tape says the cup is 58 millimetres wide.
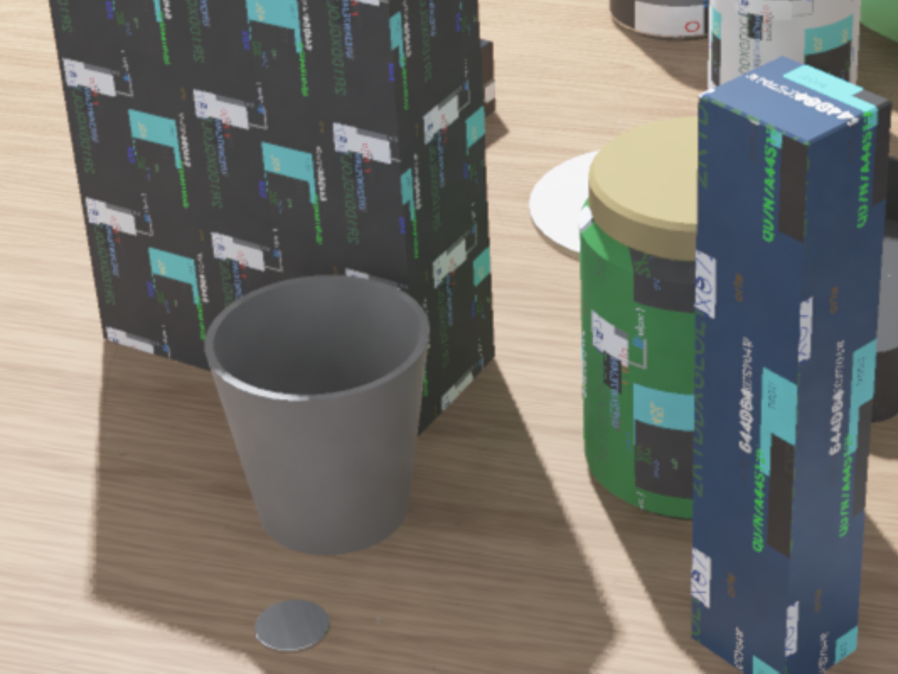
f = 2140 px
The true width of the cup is 58 millimetres.
